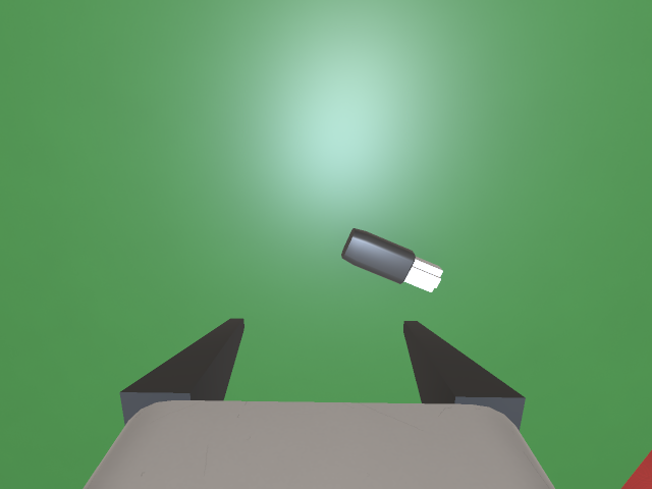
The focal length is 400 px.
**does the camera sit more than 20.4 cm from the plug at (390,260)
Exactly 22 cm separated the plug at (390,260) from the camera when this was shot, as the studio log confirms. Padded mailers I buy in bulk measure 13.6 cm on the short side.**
Yep.

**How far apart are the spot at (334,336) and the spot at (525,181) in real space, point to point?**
Approximately 14.5 cm.

